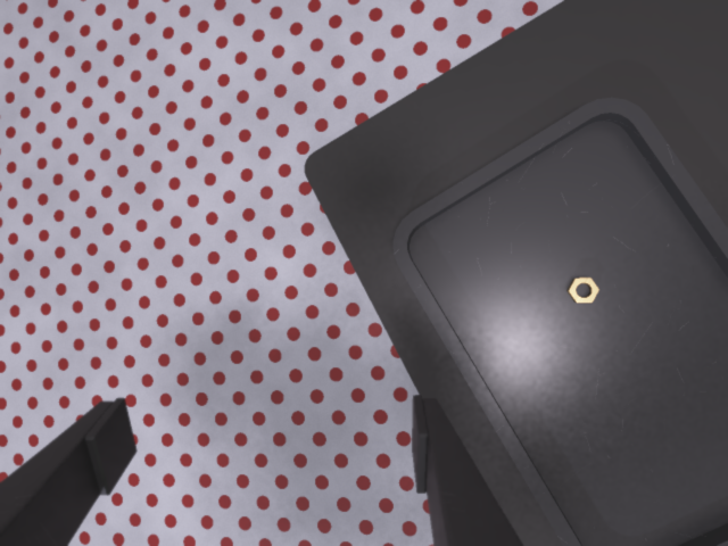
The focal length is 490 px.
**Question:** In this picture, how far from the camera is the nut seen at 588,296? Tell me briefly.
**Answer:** Approximately 259 mm.

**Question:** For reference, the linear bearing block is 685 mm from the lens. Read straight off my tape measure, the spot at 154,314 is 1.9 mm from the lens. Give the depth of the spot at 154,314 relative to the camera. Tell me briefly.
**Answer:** Roughly 320 mm. The 1.9 mm figure must have the wrong number or unit.

